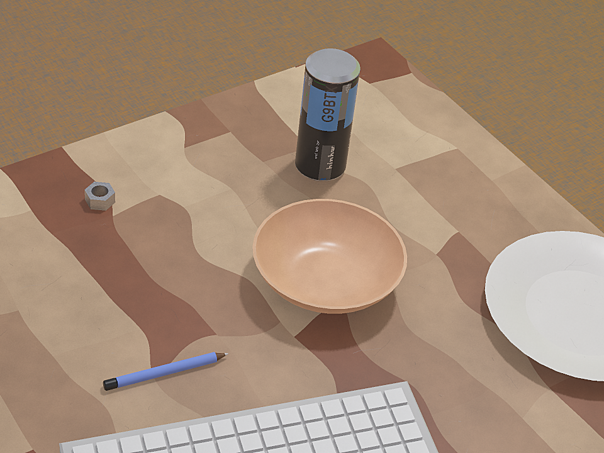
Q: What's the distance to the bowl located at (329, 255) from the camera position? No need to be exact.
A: 49 inches.
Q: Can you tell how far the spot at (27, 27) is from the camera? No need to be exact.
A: 117 inches.
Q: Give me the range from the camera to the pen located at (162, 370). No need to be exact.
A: 45 inches.
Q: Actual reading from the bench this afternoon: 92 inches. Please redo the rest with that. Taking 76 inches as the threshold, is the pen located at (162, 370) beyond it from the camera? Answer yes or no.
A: Yes.
